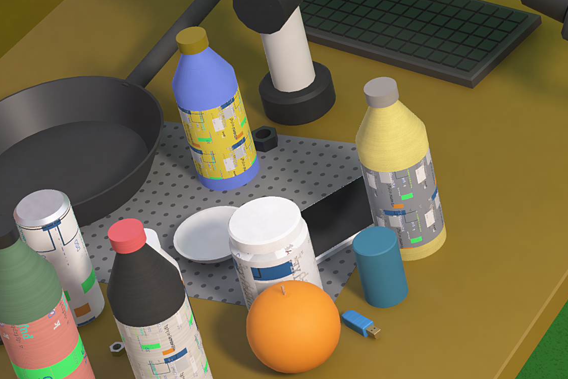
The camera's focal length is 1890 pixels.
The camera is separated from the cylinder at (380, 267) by 1.7 m.
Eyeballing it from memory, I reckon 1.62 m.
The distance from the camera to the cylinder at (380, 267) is 1.7 m.
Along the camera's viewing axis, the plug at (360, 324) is 1.71 m out.
